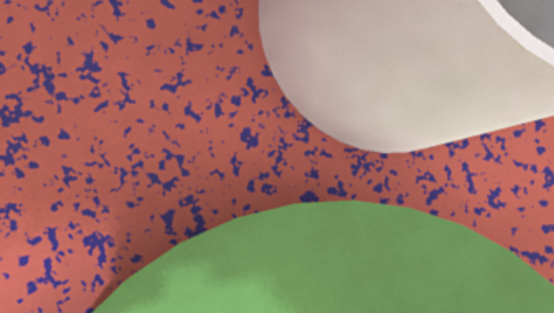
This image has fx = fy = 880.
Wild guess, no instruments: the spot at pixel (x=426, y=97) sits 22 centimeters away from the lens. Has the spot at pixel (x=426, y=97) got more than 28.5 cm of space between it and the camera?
no
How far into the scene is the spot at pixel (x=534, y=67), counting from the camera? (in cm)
17.9
